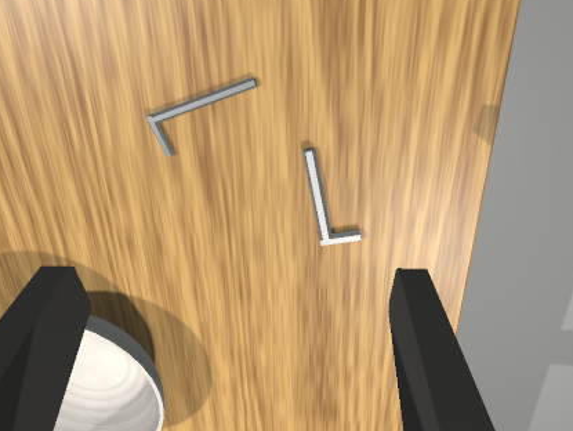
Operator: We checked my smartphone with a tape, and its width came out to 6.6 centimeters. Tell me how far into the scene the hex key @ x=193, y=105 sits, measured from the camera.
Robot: approx. 29.2 centimeters
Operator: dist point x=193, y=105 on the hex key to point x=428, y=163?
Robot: approx. 15.1 centimeters
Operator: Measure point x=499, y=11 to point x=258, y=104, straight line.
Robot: approx. 14.4 centimeters
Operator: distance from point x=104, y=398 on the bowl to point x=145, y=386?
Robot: approx. 4.9 centimeters
